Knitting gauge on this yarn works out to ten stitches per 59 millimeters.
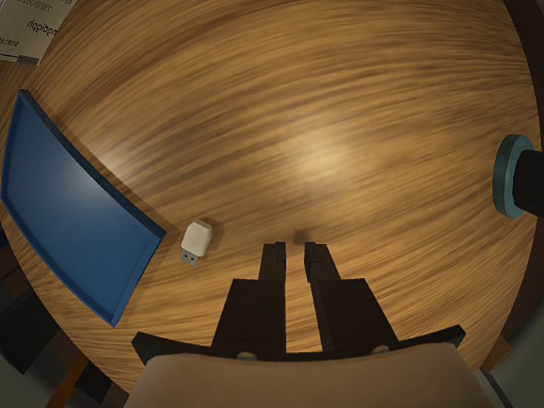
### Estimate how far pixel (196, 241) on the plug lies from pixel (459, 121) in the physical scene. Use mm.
223 millimeters.

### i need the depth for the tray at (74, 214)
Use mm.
141 millimeters.

